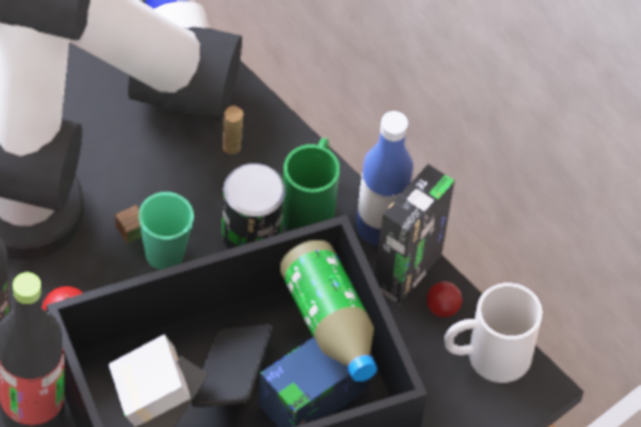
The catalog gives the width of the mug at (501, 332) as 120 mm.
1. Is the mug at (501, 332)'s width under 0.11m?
Nope.
